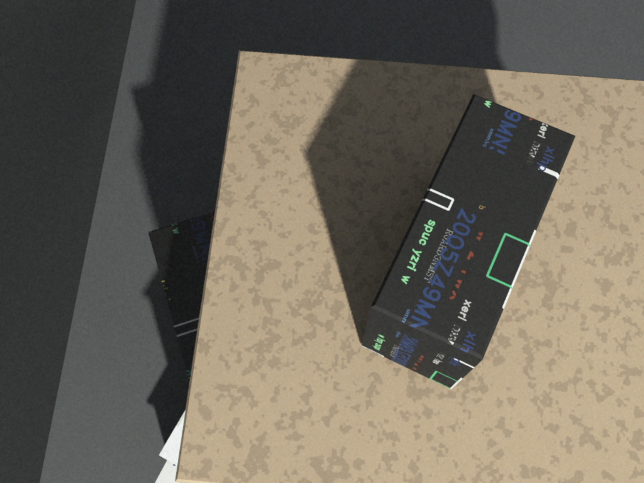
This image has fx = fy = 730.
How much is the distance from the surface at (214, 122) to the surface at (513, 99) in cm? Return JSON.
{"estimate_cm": 19.2}
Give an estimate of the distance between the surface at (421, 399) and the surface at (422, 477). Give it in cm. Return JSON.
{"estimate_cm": 2.2}
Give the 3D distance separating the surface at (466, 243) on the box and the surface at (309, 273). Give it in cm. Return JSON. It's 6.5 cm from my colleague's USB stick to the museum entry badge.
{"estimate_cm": 6.2}
